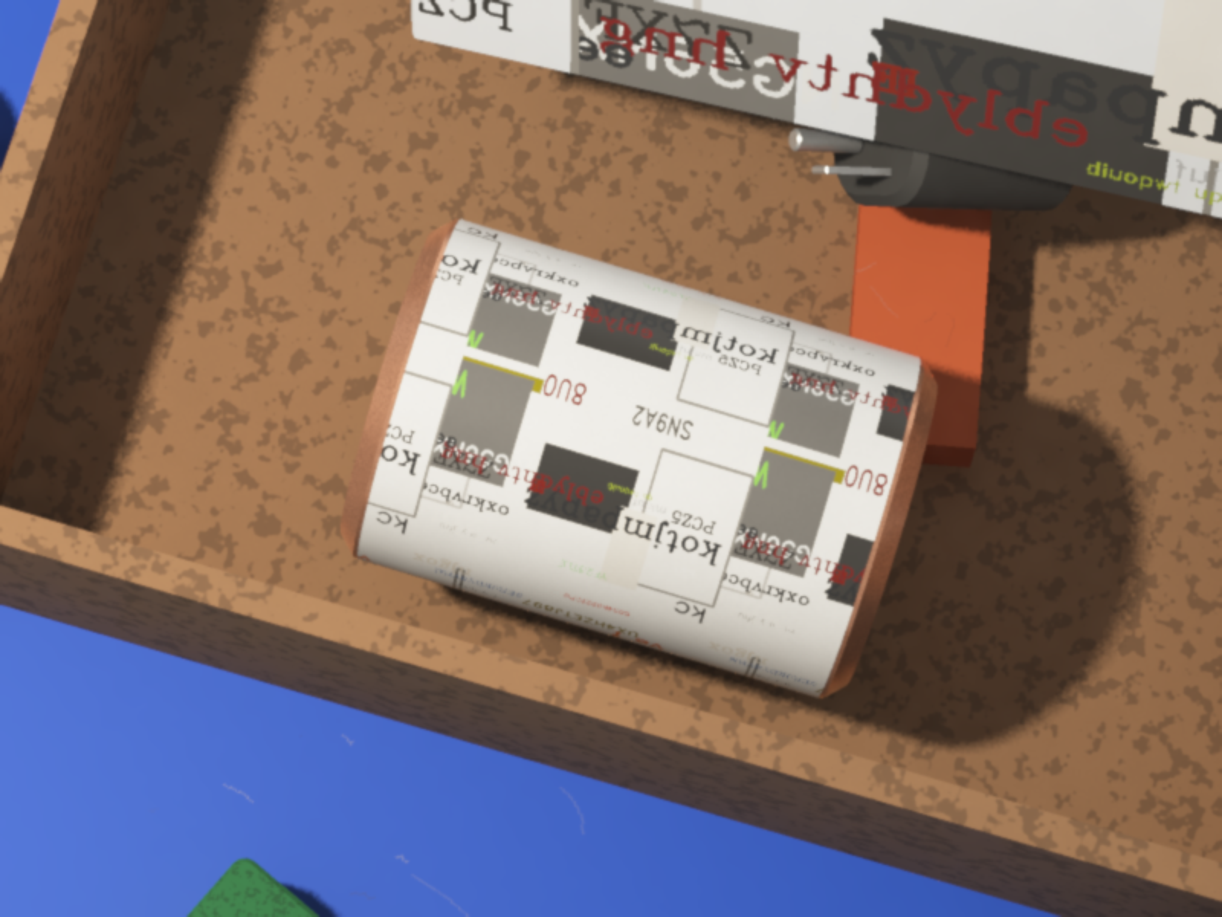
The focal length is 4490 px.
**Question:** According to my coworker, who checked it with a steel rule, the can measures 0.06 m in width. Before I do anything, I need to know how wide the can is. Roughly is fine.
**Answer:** 0.06 m

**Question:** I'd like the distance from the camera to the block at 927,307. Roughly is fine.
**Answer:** 0.81 m

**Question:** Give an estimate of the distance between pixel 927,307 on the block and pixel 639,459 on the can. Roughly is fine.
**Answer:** 0.09 m

